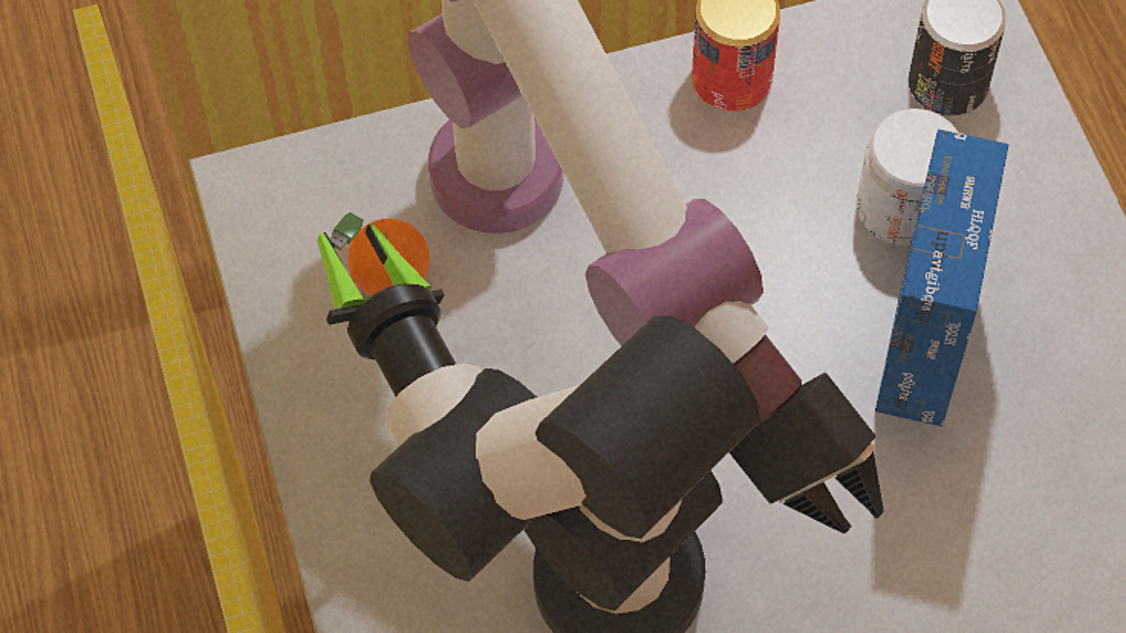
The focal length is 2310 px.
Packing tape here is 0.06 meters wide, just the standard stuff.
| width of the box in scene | 0.06 meters |
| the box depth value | 1.78 meters |
